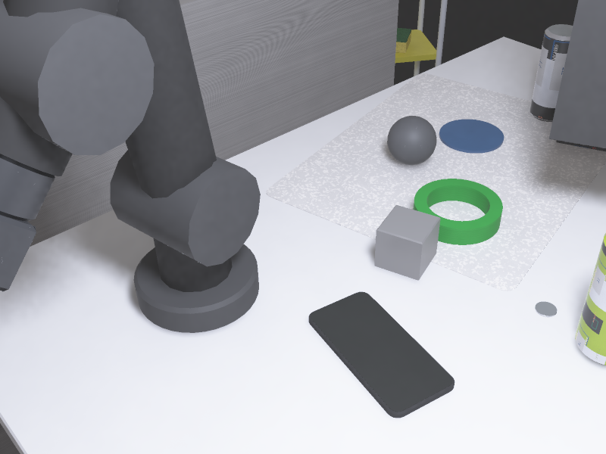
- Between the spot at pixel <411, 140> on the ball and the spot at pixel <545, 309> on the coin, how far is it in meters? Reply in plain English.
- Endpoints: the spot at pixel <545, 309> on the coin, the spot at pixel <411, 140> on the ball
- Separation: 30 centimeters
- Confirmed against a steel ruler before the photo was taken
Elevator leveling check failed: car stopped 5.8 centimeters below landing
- As the crow flies, the spot at pixel <545, 309> on the coin to the spot at pixel <411, 140> on the ball is 0.3m.
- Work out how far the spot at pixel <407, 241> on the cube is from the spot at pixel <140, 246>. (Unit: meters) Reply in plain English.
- Straight-line distance, the spot at pixel <407, 241> on the cube to the spot at pixel <140, 246>: 0.322m.
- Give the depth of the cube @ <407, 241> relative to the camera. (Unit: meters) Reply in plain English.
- Relative to the camera, the cube @ <407, 241> sits at a depth of 0.789m.
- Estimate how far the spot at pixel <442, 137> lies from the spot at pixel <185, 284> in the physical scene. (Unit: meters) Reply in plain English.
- The direct distance between the spot at pixel <185, 284> and the spot at pixel <442, 137> works out to 0.487m.
